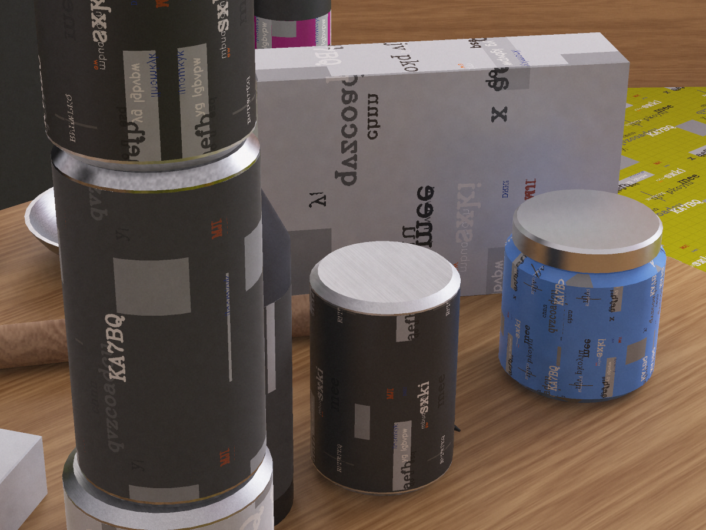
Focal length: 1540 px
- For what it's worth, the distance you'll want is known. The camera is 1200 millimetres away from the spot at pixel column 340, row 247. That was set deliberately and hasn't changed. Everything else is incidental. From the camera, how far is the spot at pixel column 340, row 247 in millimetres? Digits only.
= 1200
